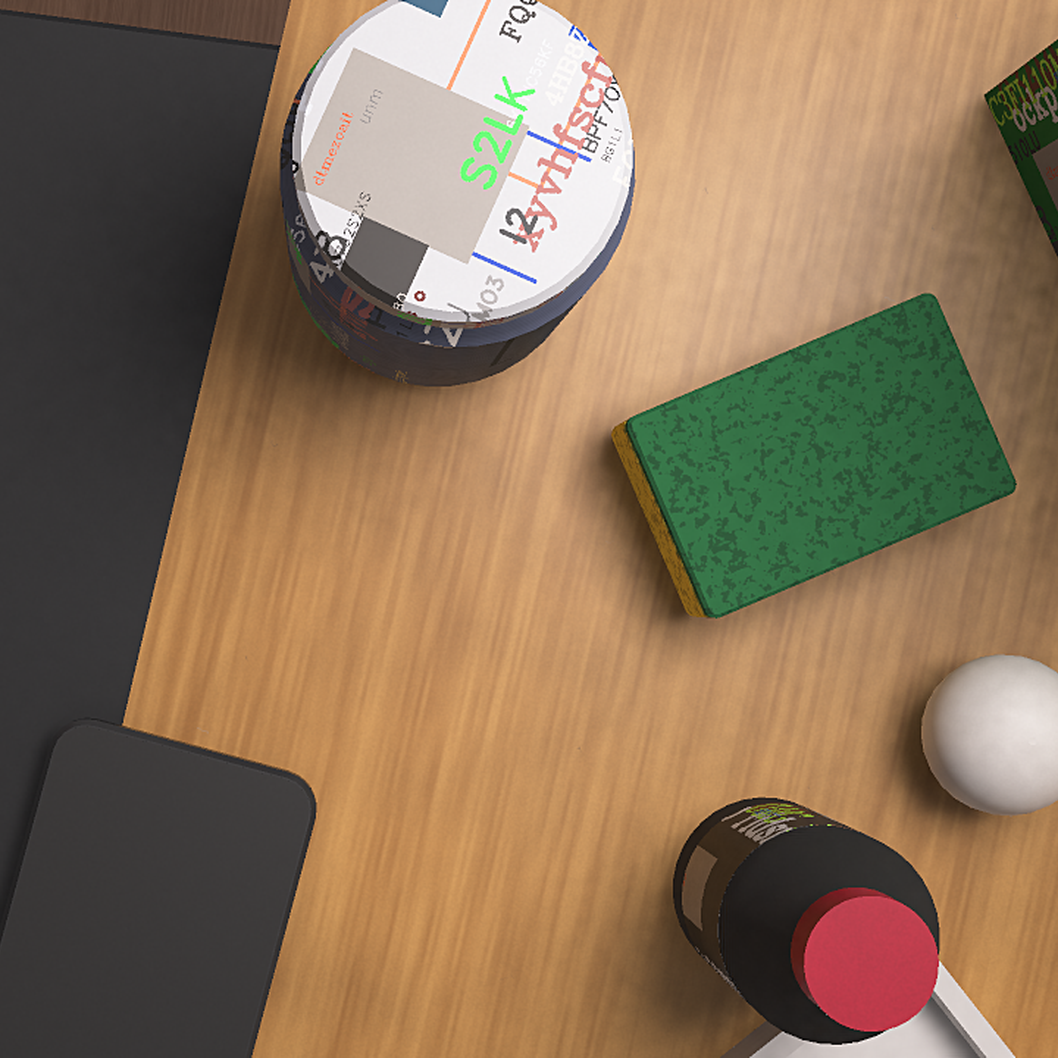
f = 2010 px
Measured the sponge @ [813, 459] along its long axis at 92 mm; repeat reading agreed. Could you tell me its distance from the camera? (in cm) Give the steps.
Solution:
Physical size = 9.2 cm (your figure)
Edges: (651, 527), (976, 389)
Size in pixels = √((976 − 651)² + (527 − 389)²) = 353 px
Depth = focal length × physical size / size in pixels = 2010 × 9.2 / 353 = 52.4 cm
